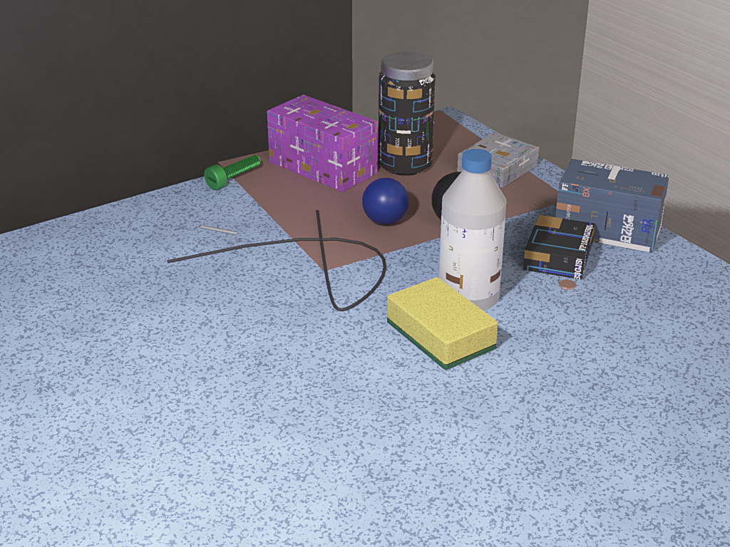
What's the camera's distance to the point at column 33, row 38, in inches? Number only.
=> 62
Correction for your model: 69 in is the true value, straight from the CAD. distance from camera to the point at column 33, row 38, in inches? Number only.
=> 69
